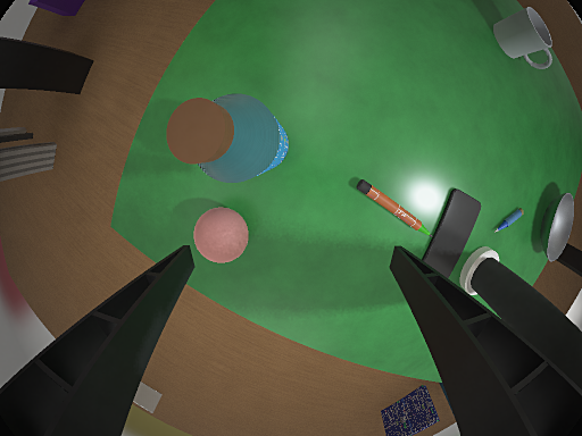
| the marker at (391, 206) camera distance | 25.2 cm. |
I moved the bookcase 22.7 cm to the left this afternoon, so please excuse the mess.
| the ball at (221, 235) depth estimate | 22.2 cm. |
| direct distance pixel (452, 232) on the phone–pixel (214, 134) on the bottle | 33 cm. |
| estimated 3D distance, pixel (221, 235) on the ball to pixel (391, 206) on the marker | 20.3 cm. |
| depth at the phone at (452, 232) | 26.2 cm. |
